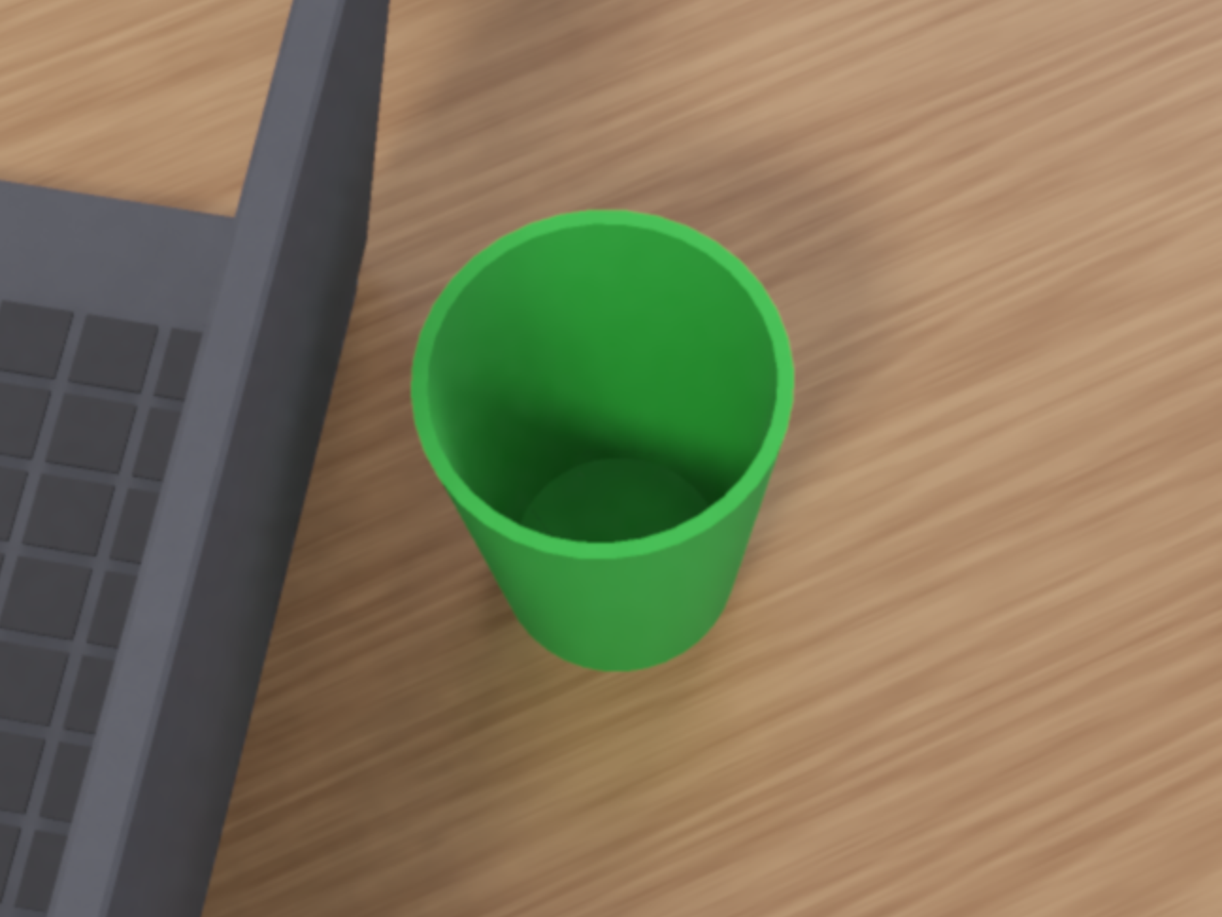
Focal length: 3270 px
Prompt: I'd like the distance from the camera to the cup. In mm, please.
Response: Approximately 690 mm.

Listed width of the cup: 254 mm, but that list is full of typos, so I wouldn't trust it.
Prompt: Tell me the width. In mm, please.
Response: 70 mm, roughly.

